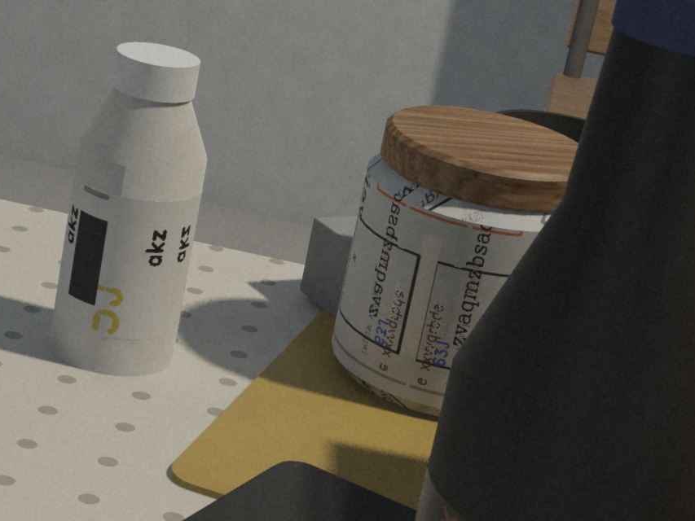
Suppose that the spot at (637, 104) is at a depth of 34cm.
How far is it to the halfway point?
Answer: 17cm
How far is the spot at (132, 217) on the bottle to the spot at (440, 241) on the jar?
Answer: Around 11cm
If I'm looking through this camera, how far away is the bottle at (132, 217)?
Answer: Around 64.3cm
